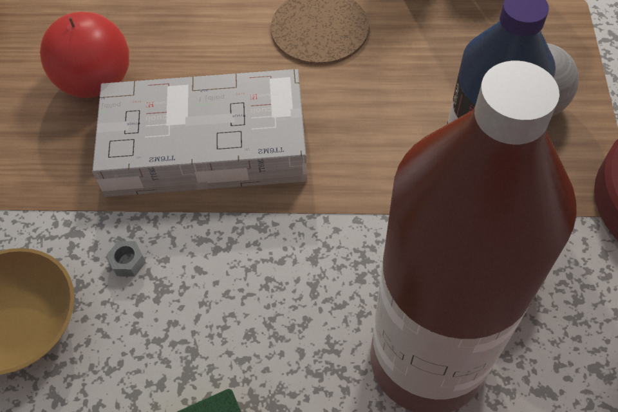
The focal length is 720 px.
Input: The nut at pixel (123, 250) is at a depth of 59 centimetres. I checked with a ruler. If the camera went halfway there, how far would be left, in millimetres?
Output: That comes to 295 mm.
